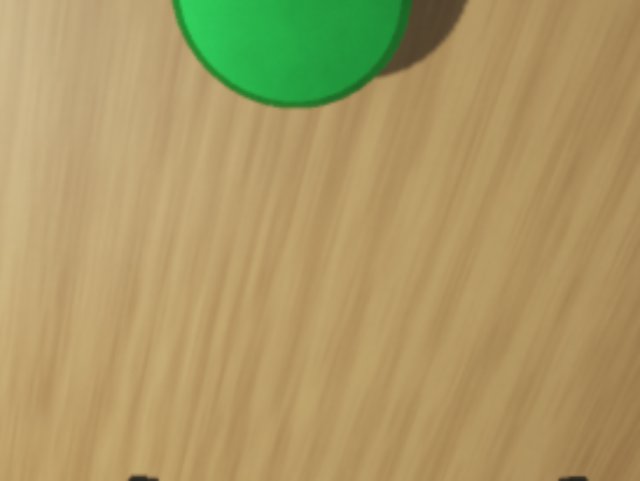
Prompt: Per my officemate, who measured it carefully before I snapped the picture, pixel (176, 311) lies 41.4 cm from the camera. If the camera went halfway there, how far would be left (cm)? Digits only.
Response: 20.7

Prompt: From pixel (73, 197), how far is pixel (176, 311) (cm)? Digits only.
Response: 8.6

